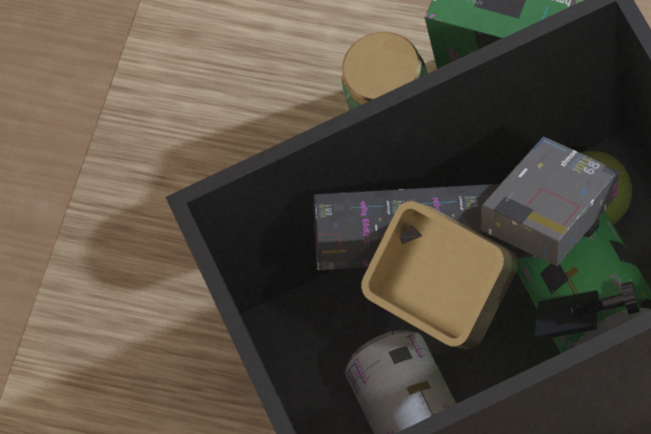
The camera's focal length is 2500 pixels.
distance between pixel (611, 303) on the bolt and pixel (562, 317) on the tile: 4 centimeters
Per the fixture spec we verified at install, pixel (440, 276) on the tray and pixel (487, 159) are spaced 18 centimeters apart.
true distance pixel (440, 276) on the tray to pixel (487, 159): 18 centimeters
